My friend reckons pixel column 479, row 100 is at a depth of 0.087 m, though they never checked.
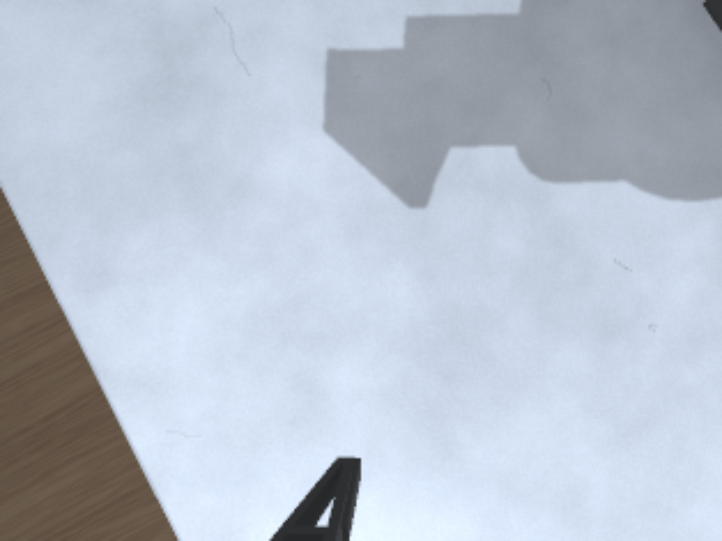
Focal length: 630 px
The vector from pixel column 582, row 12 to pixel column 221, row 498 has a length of 0.217 m.
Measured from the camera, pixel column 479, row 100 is 0.227 m away.
